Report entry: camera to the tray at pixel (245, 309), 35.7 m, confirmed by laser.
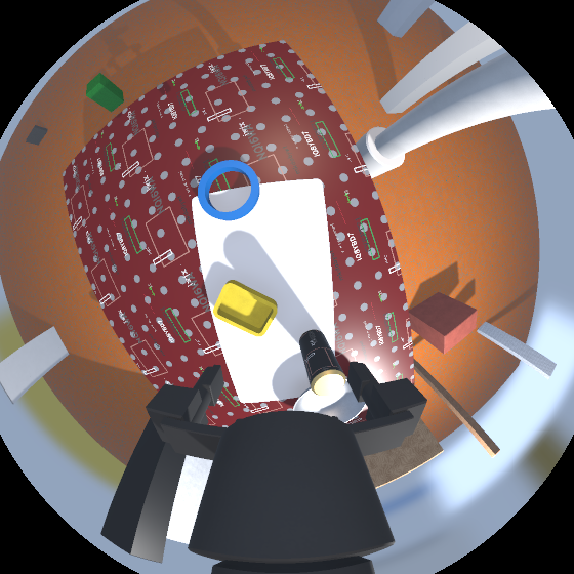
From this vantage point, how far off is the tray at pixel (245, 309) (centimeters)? I think there's been a mix-up: it looks like 35.7 cm, not 35.7 m.
